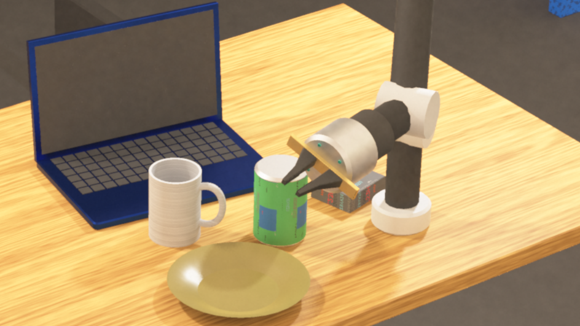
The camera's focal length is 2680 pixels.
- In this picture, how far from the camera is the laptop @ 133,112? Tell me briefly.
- 3.92 m.
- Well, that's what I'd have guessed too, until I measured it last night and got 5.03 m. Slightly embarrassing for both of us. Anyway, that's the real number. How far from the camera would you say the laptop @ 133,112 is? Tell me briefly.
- 5.03 m, as you mentioned.
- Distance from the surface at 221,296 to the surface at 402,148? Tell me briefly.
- Straight line: 0.43 m.
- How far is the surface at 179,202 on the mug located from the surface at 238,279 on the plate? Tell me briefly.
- Straight line: 0.18 m.
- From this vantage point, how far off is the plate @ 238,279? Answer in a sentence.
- The depth is 4.64 m.
